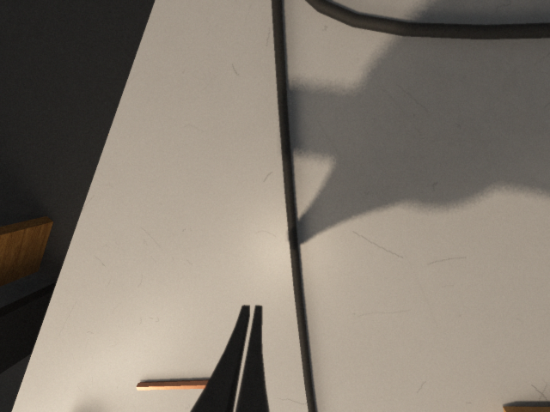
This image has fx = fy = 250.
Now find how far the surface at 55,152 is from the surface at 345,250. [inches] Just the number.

52.6

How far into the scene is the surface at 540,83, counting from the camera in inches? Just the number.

3.7

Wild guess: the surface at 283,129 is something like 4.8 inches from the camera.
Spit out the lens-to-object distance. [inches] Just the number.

4.6

